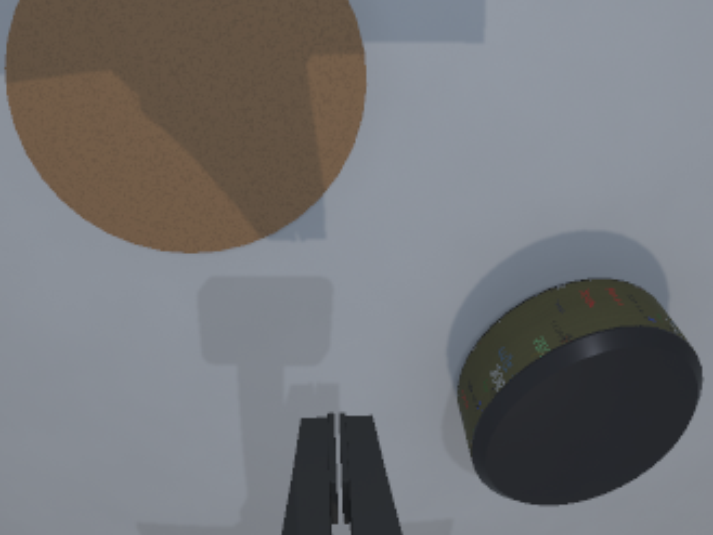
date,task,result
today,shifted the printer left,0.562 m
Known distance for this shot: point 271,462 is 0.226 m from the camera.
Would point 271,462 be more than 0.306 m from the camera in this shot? No.
